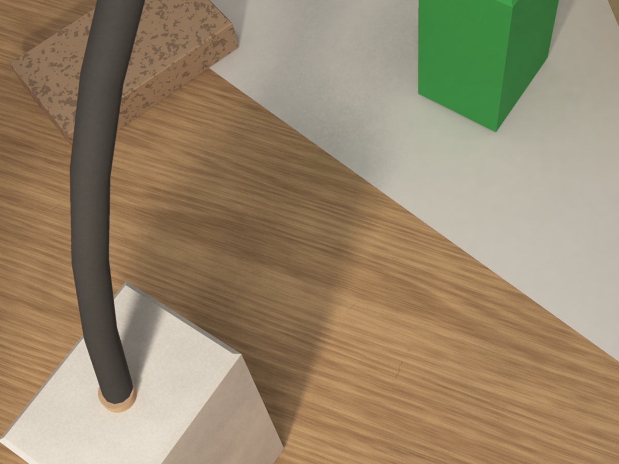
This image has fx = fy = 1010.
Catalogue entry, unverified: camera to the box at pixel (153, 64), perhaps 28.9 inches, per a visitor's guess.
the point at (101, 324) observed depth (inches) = 12.6
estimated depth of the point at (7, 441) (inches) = 14.3
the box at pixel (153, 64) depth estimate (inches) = 22.7
